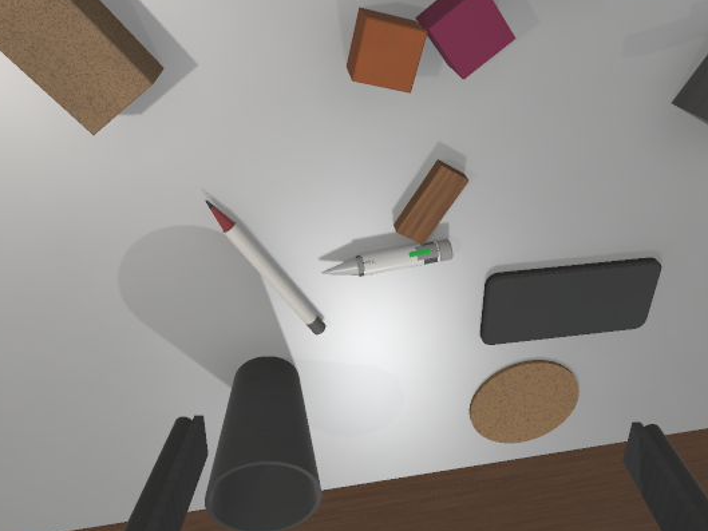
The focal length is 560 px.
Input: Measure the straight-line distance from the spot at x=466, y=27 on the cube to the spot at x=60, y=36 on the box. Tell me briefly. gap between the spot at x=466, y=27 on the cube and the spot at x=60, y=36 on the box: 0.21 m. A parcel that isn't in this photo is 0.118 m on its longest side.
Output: Based on your figure, 0.21 m.
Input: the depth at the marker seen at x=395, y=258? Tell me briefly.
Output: 0.405 m.
